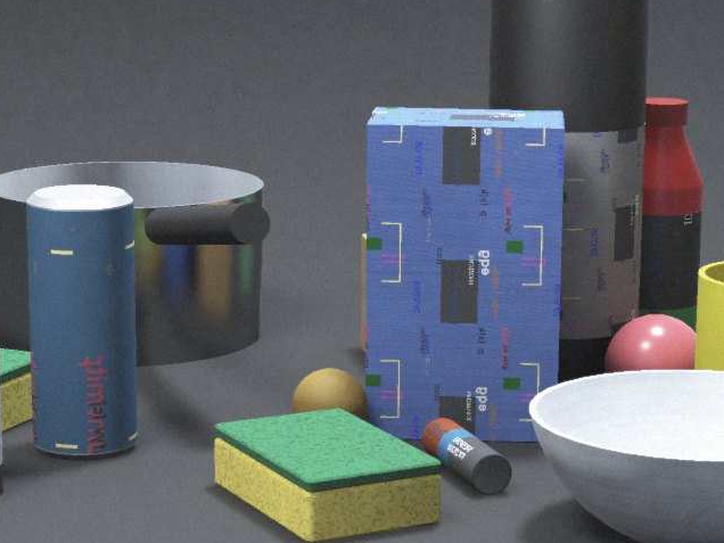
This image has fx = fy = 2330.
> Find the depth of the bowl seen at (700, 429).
About 1140 mm.
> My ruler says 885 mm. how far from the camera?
885 mm.
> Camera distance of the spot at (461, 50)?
About 2340 mm.
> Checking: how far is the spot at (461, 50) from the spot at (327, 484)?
About 1555 mm.
